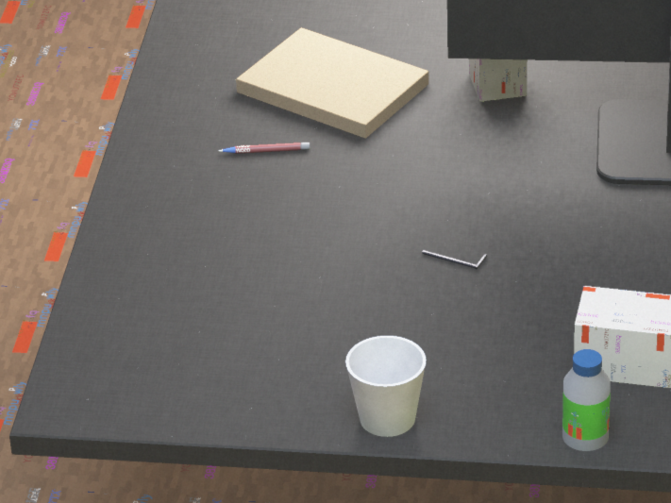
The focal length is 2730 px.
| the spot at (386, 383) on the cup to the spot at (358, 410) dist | 0.05 m |
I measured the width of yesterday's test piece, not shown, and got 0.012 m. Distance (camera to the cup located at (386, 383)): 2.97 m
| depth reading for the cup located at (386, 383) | 2.97 m |
